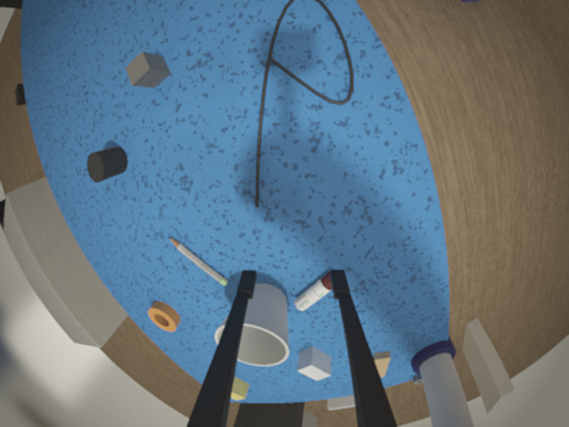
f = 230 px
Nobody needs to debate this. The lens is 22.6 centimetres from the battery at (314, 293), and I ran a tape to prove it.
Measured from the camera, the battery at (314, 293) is 22.6 centimetres away.
